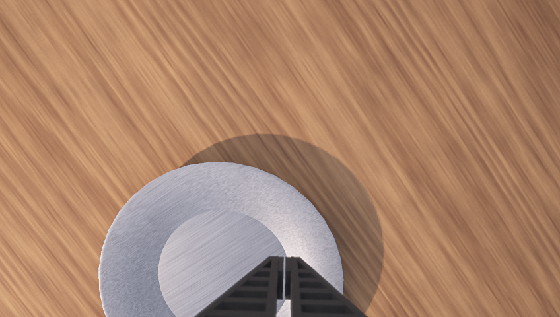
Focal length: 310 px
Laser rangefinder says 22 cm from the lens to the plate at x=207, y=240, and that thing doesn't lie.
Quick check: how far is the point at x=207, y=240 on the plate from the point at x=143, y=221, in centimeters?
Going straight from the point at x=207, y=240 on the plate to the point at x=143, y=221 covers 4.6 cm.

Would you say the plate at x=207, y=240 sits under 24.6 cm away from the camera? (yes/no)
yes

